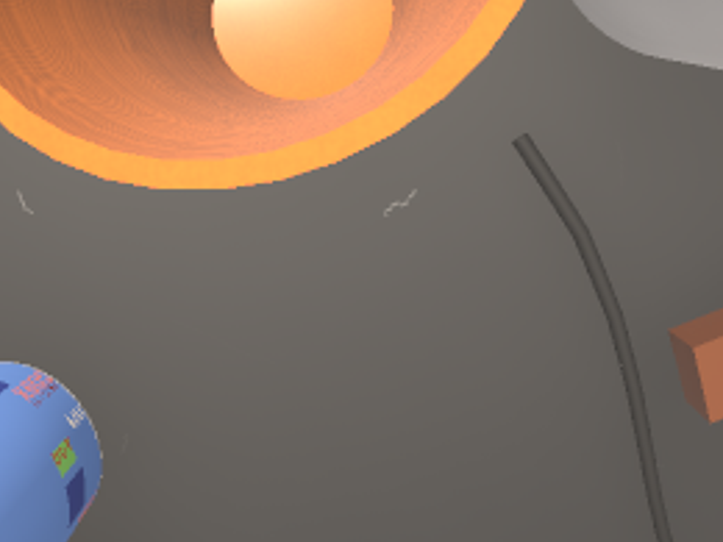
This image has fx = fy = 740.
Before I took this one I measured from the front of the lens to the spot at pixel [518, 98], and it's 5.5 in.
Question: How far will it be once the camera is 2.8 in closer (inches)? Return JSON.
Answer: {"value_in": 2.7}

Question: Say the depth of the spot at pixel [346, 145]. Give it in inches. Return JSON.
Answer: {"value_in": 2.2}

